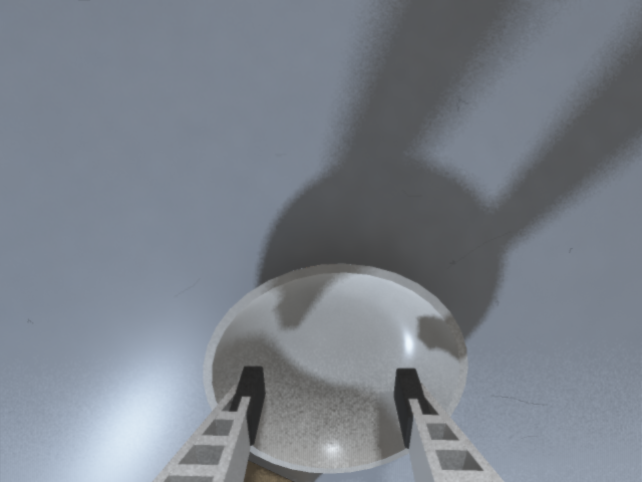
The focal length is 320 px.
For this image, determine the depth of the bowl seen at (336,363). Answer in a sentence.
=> The camera is separated from the bowl seen at (336,363) by 135 mm.
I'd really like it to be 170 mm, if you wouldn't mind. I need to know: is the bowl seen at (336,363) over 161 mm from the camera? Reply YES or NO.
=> NO
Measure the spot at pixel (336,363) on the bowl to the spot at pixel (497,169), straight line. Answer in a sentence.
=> The straight-line distance between the spot at pixel (336,363) on the bowl and the spot at pixel (497,169) is 97 mm.
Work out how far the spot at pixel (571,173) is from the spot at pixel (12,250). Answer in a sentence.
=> The straight-line distance between the spot at pixel (571,173) and the spot at pixel (12,250) is 204 mm.
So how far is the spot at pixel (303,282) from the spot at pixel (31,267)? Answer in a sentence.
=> A straight line from the spot at pixel (303,282) to the spot at pixel (31,267) would be 103 mm long.
